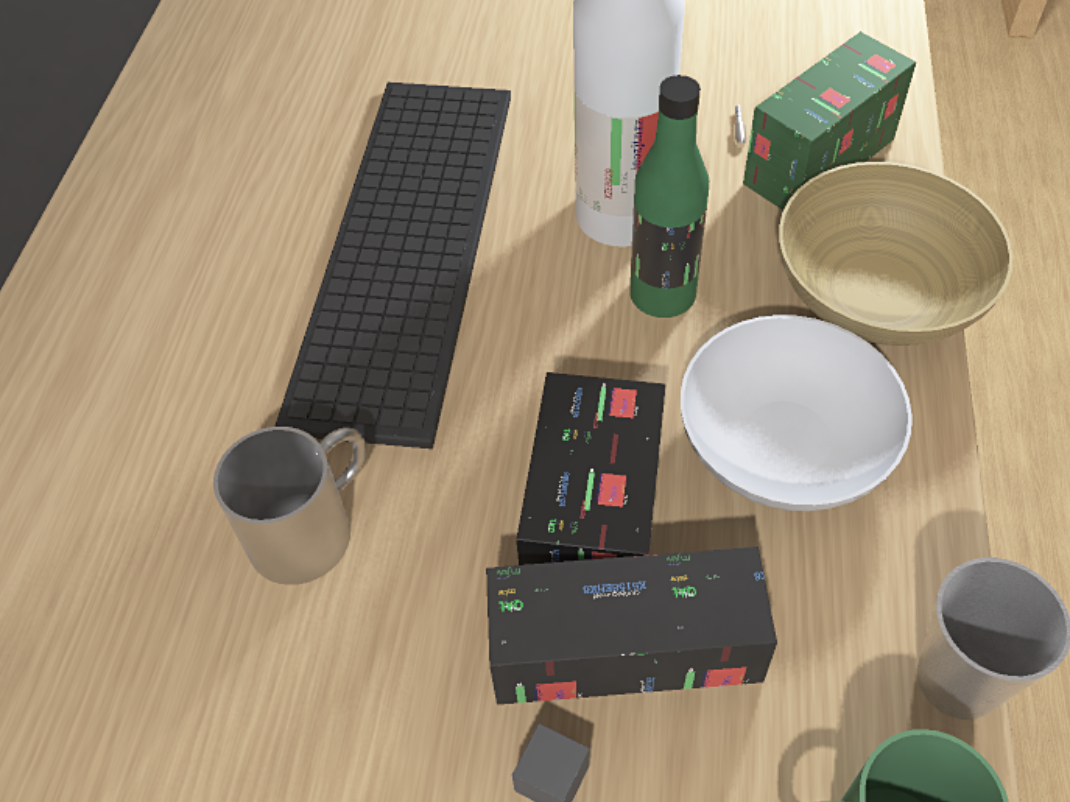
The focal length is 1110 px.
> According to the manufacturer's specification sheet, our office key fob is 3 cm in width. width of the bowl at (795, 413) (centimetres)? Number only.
17.8
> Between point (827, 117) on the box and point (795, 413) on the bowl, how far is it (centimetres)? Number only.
27.7
